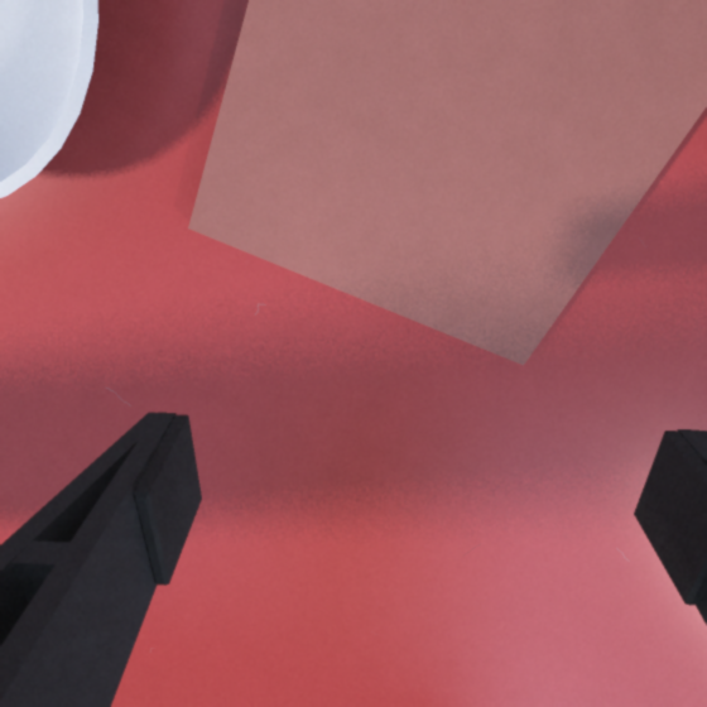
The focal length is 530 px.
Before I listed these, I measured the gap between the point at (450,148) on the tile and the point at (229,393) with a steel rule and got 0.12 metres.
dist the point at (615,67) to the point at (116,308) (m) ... 0.173
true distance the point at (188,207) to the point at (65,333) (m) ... 0.072
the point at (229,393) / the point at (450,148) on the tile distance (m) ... 0.12
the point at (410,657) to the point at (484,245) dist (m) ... 0.238
